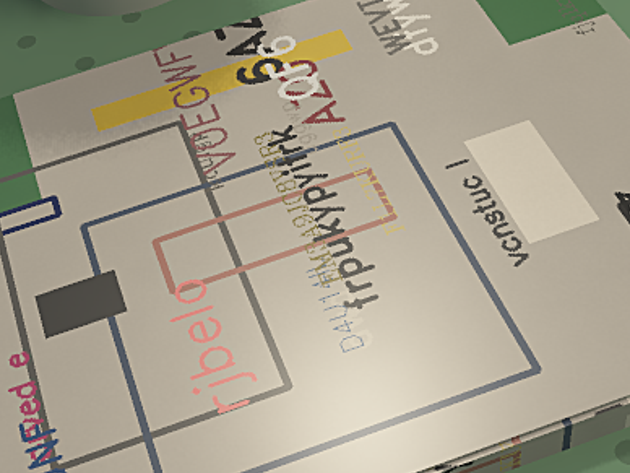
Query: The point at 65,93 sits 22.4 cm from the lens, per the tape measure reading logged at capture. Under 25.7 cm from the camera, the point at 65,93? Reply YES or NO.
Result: YES
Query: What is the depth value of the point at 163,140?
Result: around 21.3 cm
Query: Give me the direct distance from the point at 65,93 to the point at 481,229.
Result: around 8.4 cm
